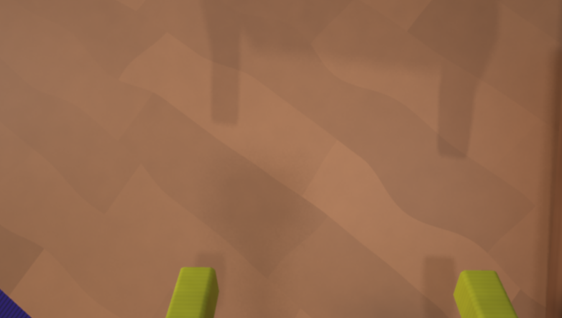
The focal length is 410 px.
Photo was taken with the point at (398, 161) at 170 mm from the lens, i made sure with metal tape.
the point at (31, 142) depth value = 193 mm.
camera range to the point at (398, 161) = 170 mm.
